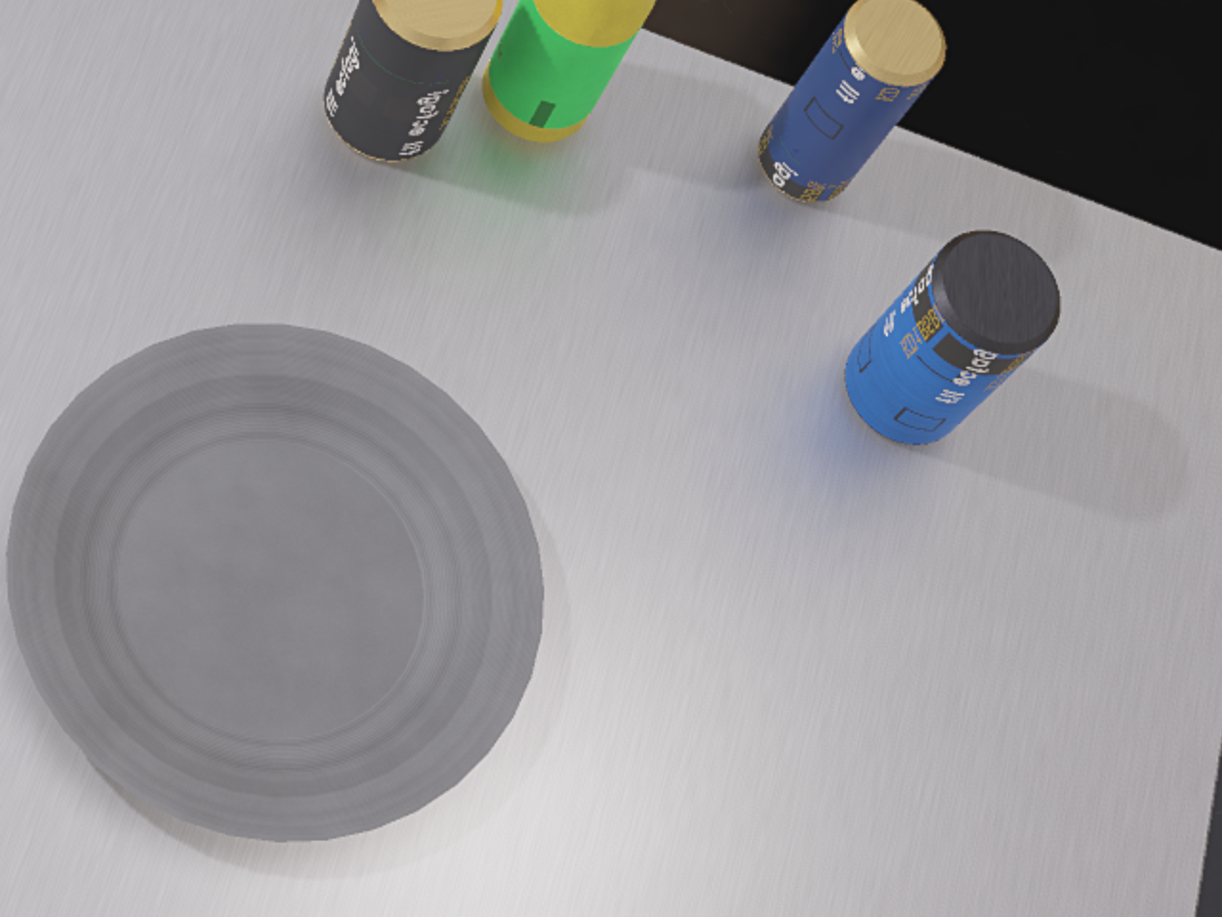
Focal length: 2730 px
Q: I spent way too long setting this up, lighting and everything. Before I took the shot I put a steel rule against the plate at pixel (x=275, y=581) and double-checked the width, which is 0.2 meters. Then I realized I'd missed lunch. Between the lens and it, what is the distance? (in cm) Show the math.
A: Physical span ≈ 20.0 cm, as given
Opposite edges: (83, 390), (466, 774)
Apparent span = √((466 − 83)² + (774 − 390)²) = 542 px
Distance from the camera = focal length × physical span ÷ apparent span = 2730 × 20.0 ÷ 542 = 100.7 cm
